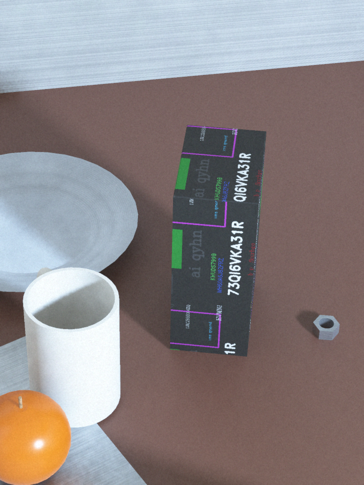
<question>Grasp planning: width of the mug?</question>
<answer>7 centimetres</answer>
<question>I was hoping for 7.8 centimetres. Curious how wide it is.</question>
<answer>7 centimetres</answer>
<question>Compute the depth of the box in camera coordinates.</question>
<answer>99.4 centimetres</answer>
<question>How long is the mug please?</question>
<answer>12.3 centimetres</answer>
